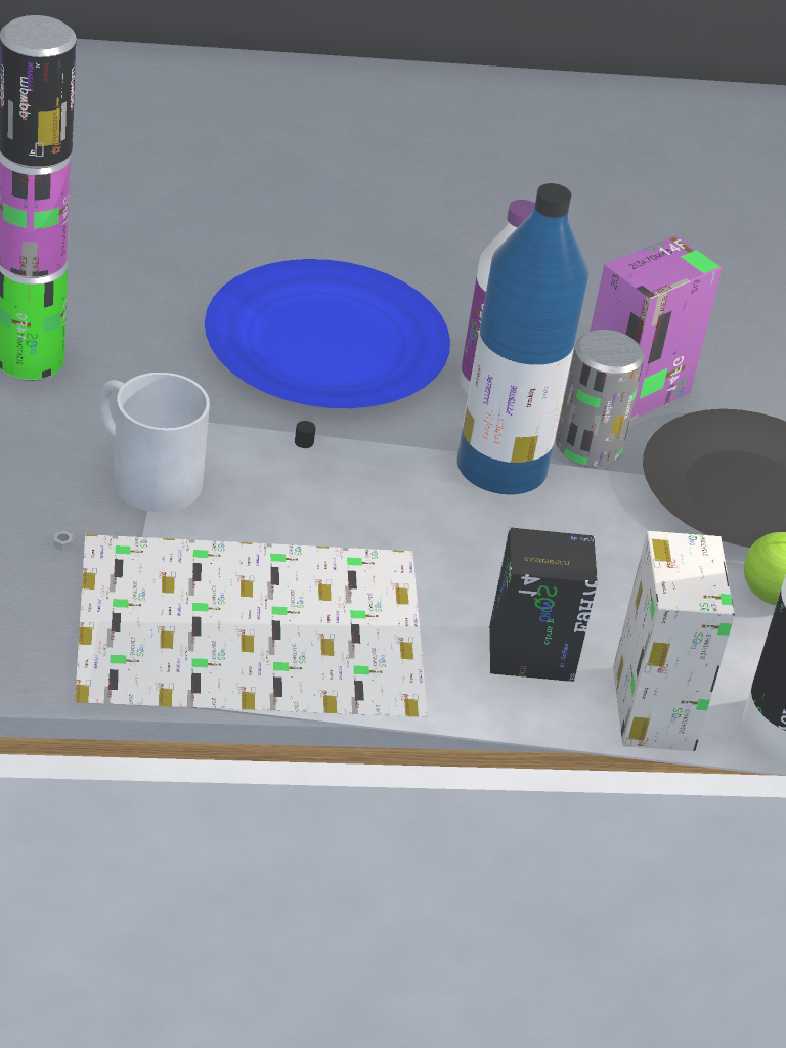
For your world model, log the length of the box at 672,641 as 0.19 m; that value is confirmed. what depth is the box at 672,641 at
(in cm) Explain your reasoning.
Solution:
Real span = 19.0 cm (from the question)
Edges: (647, 747), (700, 535)
Span in the image = sqrt((700 - 647)^2 + (747 - 535)^2) = 219 px
Focal length: about 2410 px
Distance from the camera = focal length * real span / span in the image = 2410 * 19.0 / 219 = 209.1 cm
